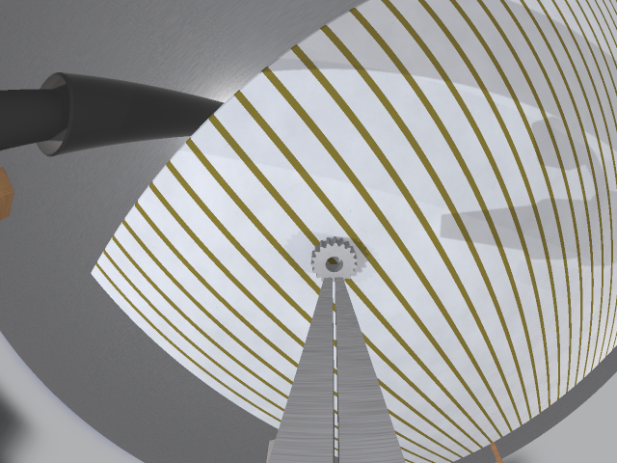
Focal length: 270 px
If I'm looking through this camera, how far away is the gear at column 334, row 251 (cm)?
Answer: 20.8
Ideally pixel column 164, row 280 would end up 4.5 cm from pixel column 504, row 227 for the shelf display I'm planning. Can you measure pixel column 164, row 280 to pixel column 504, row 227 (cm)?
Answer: 34
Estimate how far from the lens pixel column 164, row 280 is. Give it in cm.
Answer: 24.4
